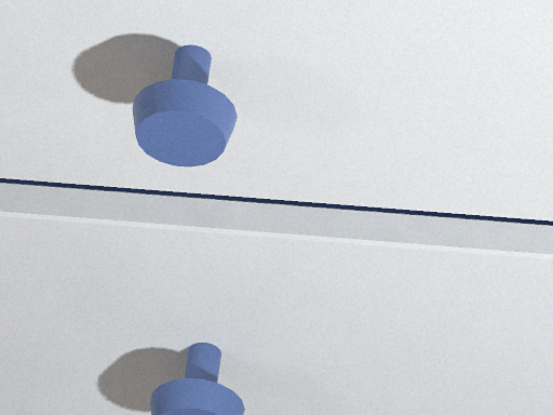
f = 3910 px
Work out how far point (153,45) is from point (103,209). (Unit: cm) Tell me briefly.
About 8.3 cm.
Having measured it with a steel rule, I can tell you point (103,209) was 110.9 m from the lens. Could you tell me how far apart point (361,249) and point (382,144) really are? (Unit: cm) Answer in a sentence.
My estimate is 4.9 cm.
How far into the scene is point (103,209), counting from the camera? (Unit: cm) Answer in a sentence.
It looks closer to 110.9 cm, so I'd double-check that 110.9 m.
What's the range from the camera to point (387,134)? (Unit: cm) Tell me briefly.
Looks like 106.1 cm.
